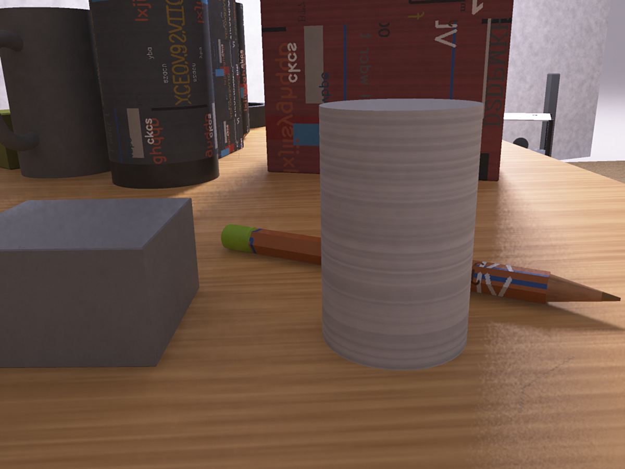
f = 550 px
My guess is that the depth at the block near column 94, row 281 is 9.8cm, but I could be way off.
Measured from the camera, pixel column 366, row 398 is 12.1cm away.
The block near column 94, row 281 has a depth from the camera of 12.8cm.
